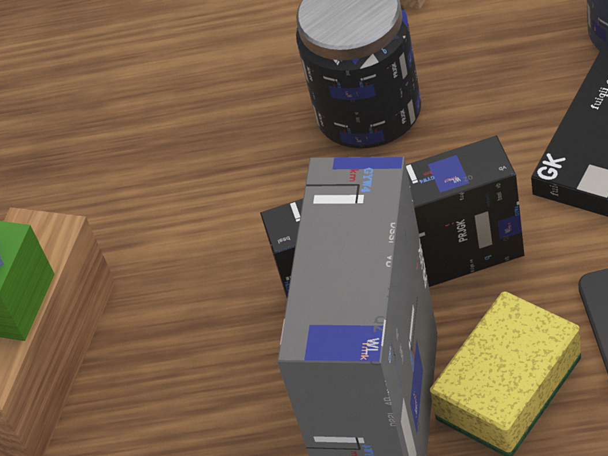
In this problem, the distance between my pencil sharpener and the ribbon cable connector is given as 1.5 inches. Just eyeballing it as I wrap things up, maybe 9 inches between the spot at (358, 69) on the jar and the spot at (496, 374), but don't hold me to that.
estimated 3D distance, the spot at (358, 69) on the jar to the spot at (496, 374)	10 inches.
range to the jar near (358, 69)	45 inches.
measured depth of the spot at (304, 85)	50 inches.
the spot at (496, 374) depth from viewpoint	41 inches.
